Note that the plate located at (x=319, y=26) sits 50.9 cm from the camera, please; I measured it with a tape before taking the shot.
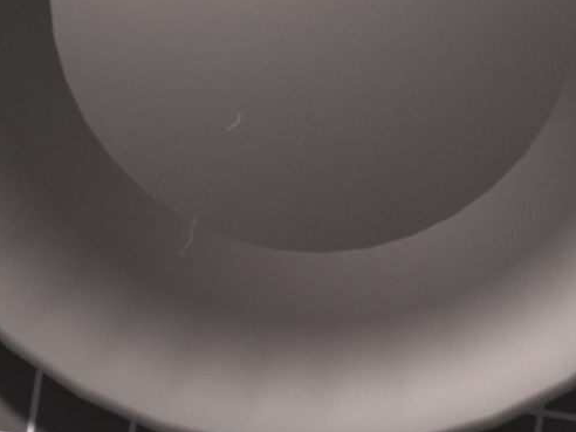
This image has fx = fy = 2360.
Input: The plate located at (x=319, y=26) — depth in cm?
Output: 50.9 centimetres.
